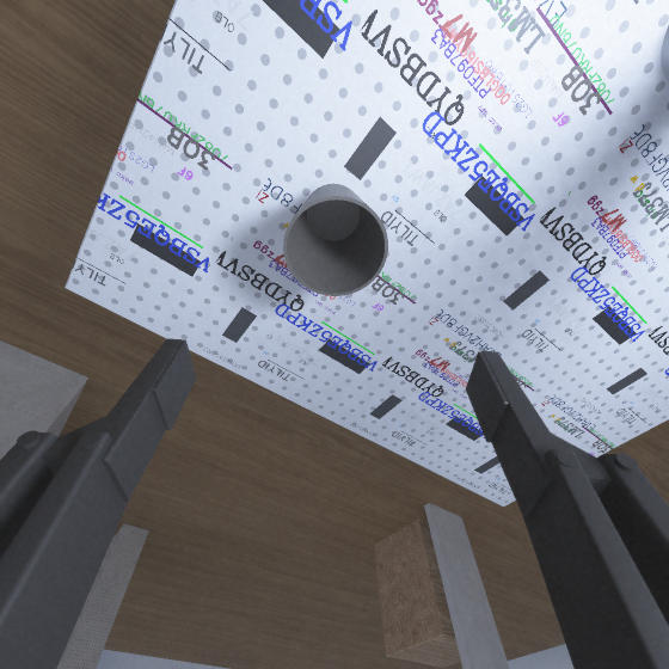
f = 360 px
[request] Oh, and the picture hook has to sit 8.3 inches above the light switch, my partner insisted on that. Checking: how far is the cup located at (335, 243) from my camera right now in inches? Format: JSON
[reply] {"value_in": 16}
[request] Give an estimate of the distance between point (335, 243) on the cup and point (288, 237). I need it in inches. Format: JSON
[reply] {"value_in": 4.3}
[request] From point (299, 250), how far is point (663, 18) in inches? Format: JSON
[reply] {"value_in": 14.6}
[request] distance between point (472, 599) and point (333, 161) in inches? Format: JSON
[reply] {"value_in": 78.4}
